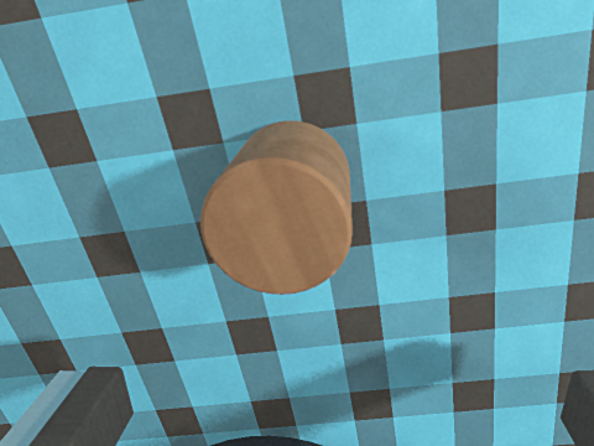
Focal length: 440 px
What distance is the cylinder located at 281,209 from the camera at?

Estimated at 7.3 cm.

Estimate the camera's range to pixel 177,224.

Somewhere near 11 cm.

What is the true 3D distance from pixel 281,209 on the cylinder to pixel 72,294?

approx 7.8 cm

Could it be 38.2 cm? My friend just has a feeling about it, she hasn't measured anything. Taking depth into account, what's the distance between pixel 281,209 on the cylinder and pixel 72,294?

~7.8 cm

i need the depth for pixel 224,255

The camera is 7.8 cm from pixel 224,255.

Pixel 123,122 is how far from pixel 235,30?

approx 3.3 cm

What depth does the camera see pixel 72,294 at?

Somewhere near 12.2 cm.

